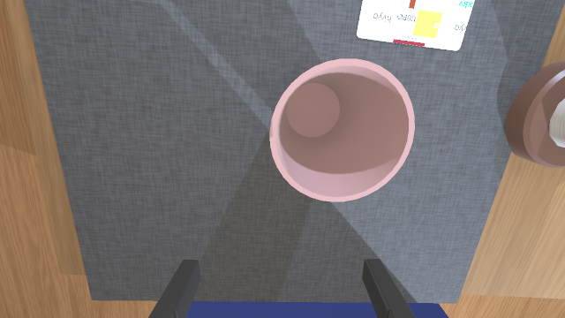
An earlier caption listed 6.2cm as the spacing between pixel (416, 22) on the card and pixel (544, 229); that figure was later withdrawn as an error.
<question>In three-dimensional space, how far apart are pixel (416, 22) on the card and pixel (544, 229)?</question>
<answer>26.1cm</answer>
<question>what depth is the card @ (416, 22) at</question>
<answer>19.8cm</answer>
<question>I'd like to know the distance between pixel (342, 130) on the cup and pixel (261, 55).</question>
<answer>8.7cm</answer>
